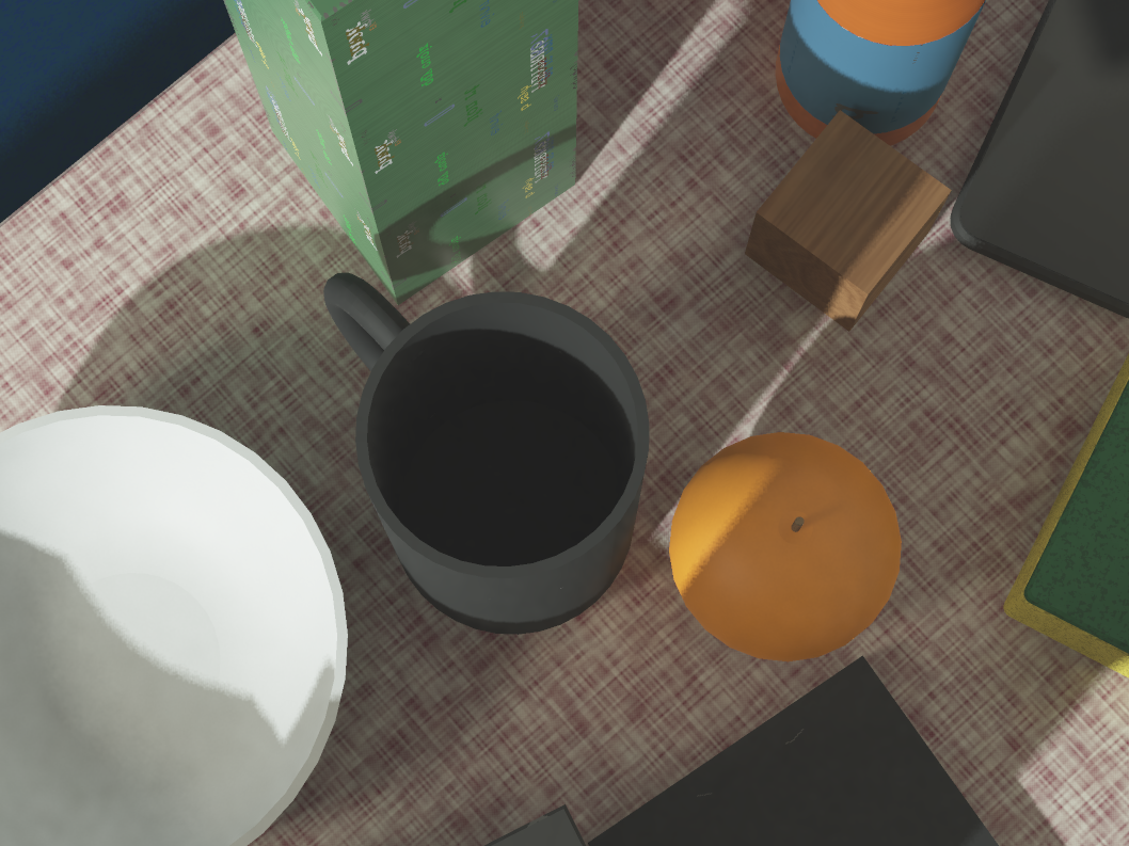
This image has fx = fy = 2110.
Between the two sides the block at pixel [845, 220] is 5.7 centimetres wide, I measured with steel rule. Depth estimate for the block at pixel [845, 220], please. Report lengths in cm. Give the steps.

Physical size: about 5.7 cm (from the question)
Opposite edges: (786, 176), (903, 263)
Apparent size = sqrt((903 - 786)^2 + (263 - 176)^2) = 146 px
Distance from the camera = focal length * physical size / apparent size = 2110 * 5.7 / 146 = 82.4 cm
